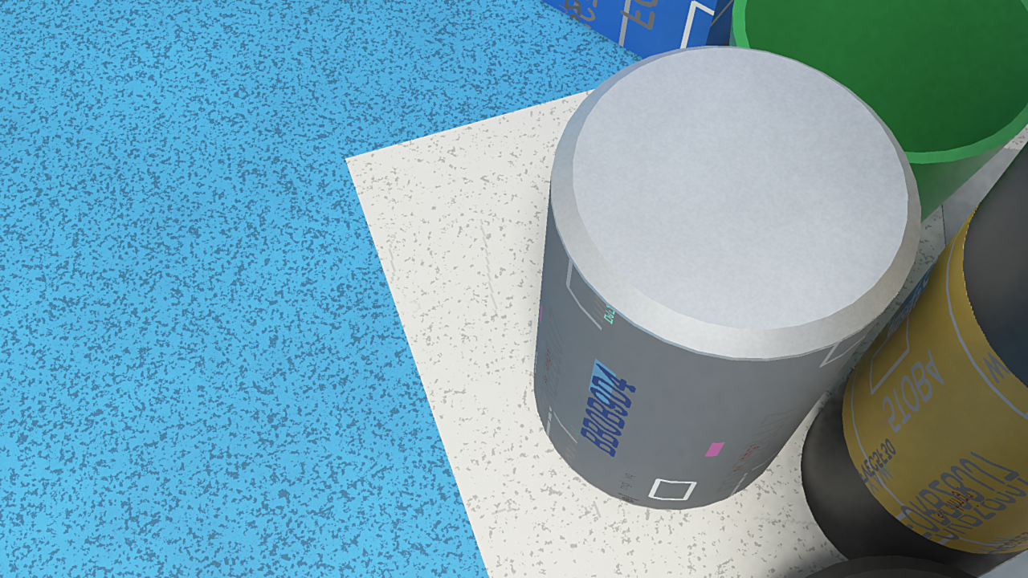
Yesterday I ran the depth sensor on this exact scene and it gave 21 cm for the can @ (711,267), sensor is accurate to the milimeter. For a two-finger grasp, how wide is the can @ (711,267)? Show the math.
Depth ≈ 21.0 cm, as given
Edge pixels: (553, 163), (837, 374)
Apparent span = √((837 - 553)² + (374 - 163)²) = 354 px
Focal length ≈ 1050 px
Actual span = depth × apparent span / focal length = 21.0 × 354 / 1050 = 7.1 cm
